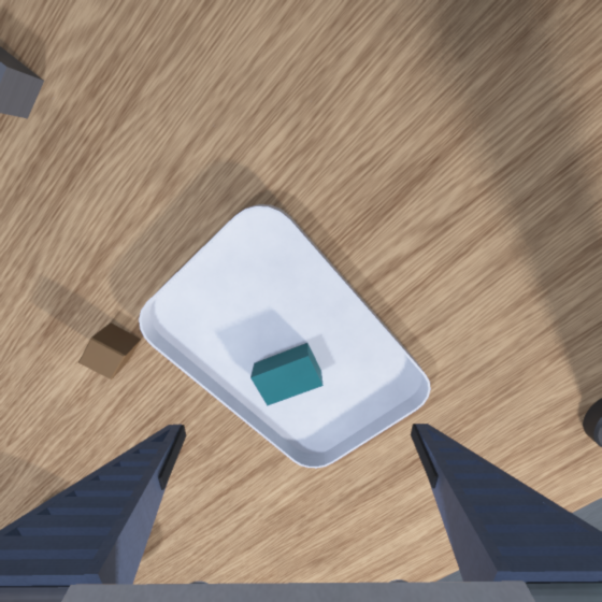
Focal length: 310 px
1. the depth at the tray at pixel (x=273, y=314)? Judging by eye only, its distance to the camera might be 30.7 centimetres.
Close to 35.1 centimetres.
